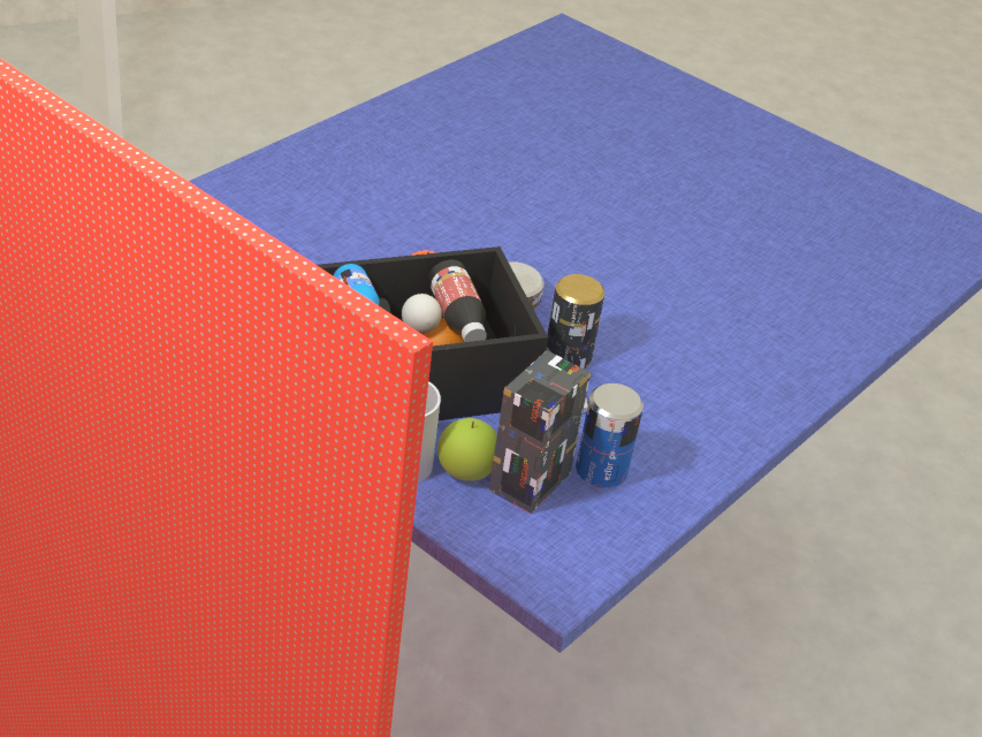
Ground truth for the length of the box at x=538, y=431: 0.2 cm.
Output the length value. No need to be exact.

About 0.2 m, going by the photo. Is 0.2 cm a typo?

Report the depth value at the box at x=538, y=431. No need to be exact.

1.7 m

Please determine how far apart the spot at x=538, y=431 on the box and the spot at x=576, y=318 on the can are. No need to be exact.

0.3 m

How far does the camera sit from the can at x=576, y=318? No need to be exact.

1.9 m

